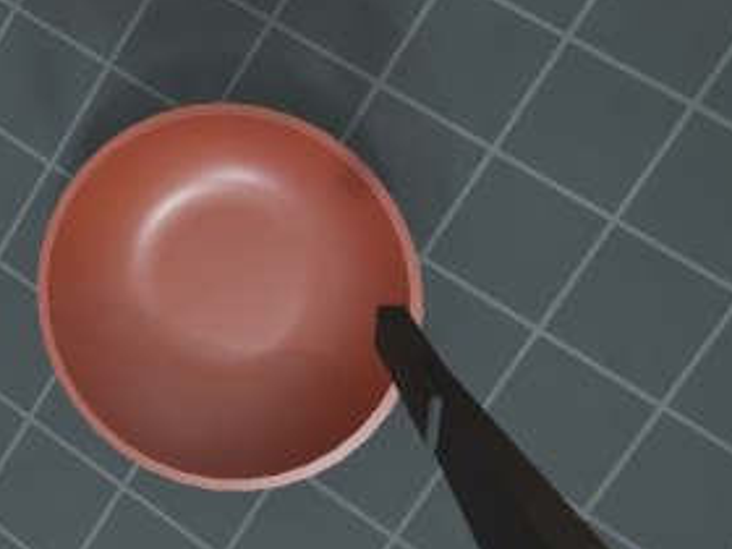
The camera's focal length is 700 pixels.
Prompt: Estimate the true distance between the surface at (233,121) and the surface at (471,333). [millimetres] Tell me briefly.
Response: Roughly 95 mm.

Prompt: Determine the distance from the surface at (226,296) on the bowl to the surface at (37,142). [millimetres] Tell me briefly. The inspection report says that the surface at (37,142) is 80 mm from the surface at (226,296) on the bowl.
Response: Using the given value, 80 mm.

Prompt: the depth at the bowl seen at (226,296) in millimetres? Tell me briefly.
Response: The camera is 217 mm from the bowl seen at (226,296).

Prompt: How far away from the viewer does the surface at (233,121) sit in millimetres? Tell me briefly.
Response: That's 190 mm.

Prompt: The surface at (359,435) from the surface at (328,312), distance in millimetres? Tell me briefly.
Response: It comes to 36 mm.

